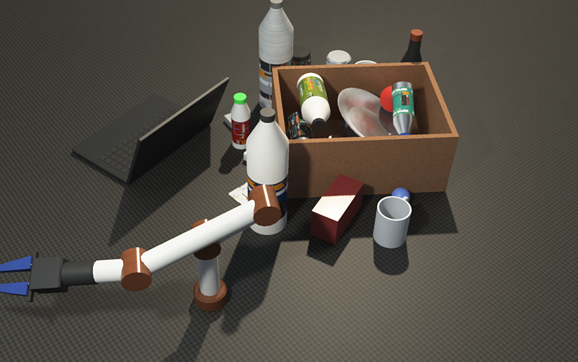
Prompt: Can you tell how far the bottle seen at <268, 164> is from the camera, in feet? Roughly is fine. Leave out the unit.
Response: 5

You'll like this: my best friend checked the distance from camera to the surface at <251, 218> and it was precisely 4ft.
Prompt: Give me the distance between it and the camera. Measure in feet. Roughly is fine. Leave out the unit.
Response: 4

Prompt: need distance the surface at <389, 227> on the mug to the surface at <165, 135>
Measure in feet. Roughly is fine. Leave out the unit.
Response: 2

